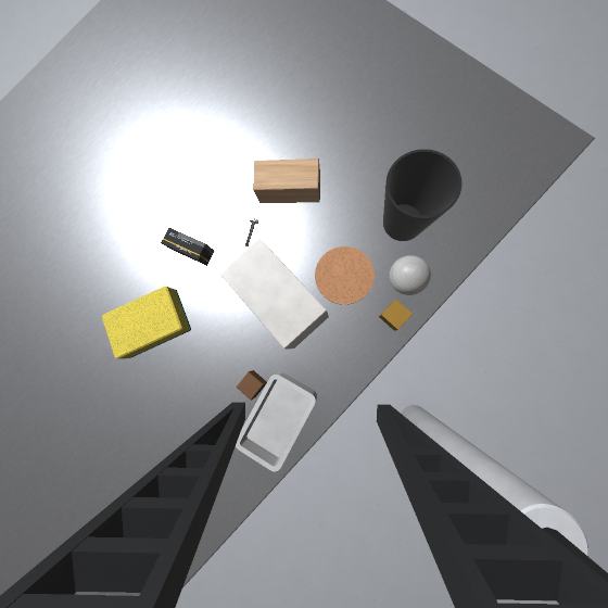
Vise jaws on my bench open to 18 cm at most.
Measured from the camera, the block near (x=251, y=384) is 43 cm away.
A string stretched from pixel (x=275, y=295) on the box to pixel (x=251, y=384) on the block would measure 14 cm.
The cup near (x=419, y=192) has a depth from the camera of 43 cm.
